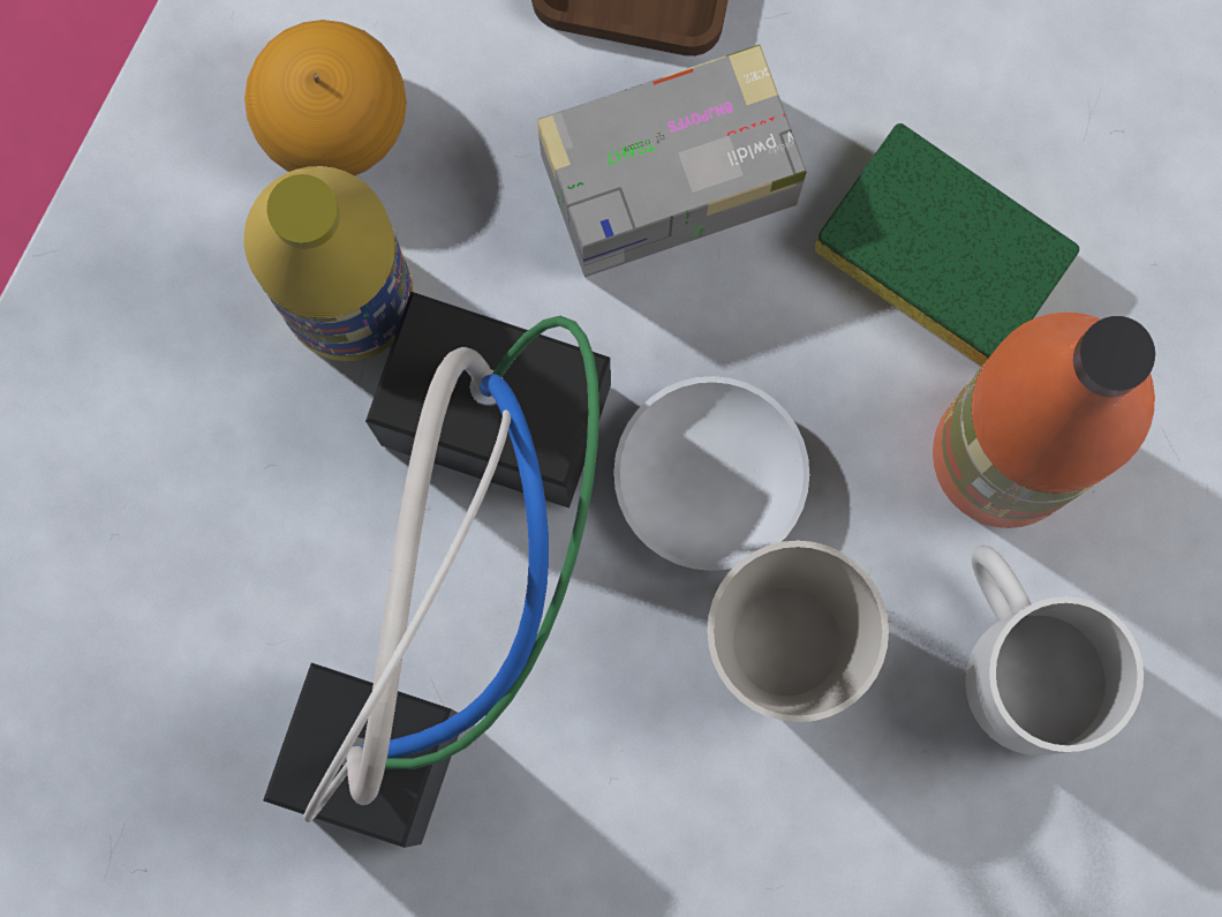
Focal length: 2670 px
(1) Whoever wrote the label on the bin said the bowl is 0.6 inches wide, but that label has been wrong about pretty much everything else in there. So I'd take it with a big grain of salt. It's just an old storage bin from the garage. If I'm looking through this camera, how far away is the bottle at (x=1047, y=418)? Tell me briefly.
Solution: Maybe 44.4 inches.
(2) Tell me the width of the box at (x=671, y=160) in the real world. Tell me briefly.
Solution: About 4.6 inches.
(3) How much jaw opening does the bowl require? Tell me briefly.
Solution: Around 3.8 inches, I'd say.
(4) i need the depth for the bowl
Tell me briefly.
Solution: Roughly 52.7 inches.
